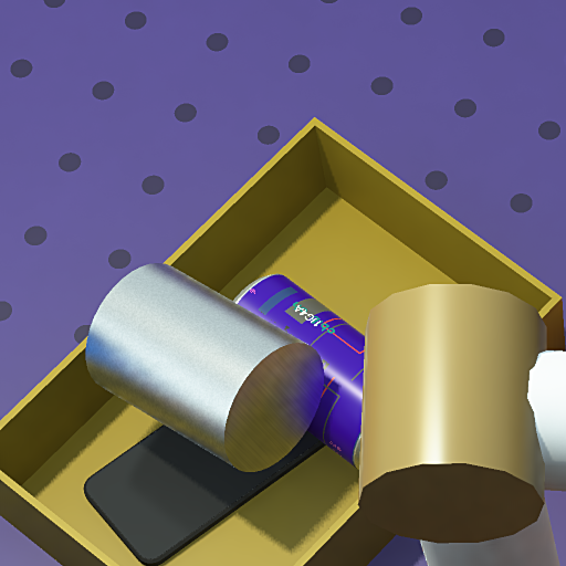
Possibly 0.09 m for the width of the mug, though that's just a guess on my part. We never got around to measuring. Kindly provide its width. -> 0.08 m
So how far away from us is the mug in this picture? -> 1.79 m
